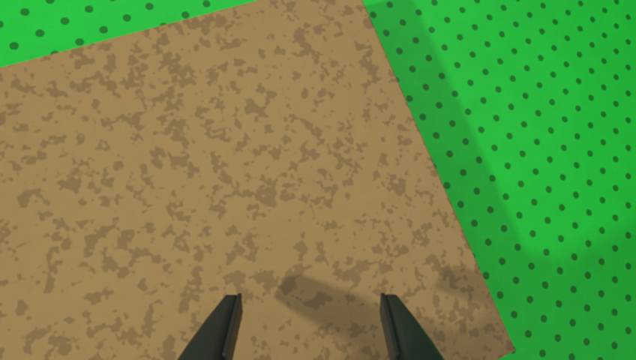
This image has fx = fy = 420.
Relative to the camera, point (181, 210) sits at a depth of 5 inches.
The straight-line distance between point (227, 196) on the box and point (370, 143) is 2 inches.
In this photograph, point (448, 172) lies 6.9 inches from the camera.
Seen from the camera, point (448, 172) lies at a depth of 6.9 inches.
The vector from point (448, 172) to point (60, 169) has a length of 5.5 inches.
